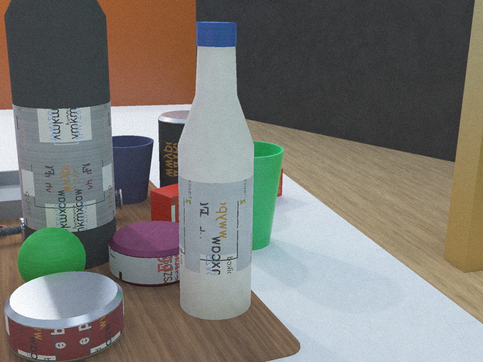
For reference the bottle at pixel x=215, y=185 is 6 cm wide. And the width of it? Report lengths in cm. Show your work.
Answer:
True span ≈ 6.0 cm, as given
Answer: 6.0 cm
